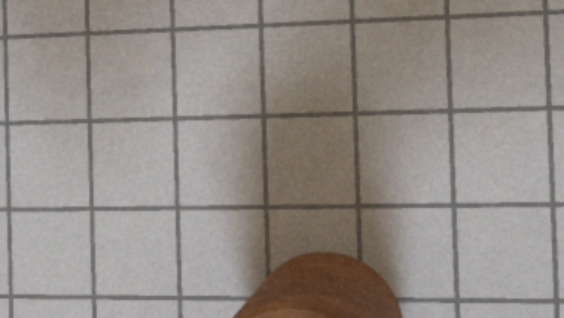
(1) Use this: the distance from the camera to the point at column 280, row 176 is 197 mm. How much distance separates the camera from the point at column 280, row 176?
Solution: 197 mm
